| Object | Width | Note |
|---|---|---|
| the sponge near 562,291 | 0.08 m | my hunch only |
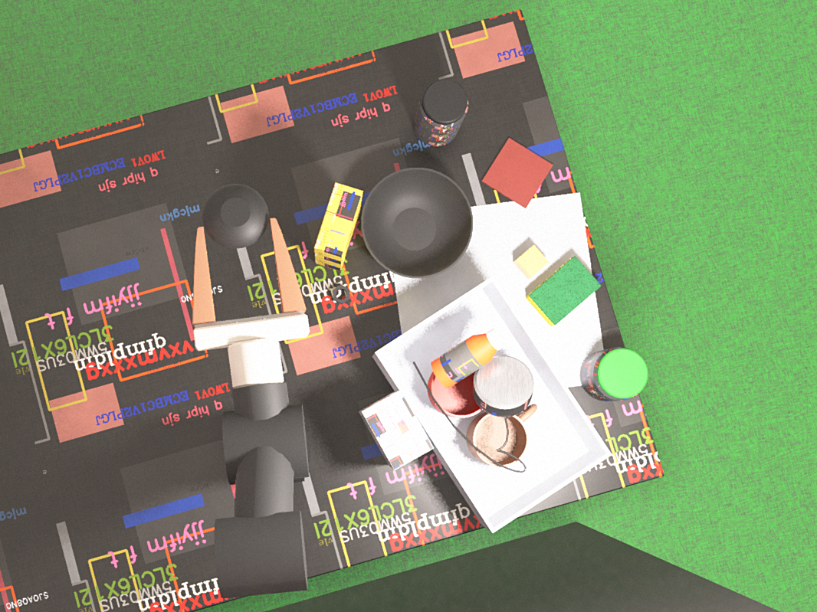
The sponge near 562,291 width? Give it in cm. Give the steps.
Depth ~ 178.4 cm
Endpoints: (549, 276), (576, 306)
Size in pixels = sqrt((576 - 549)**2 + (306 - 276)**2) = 40 px
Focal length ~ 1200 px
Real size = depth * size in pixels / focal length = 178.4 * 40 / 1200 = 5.9 cm
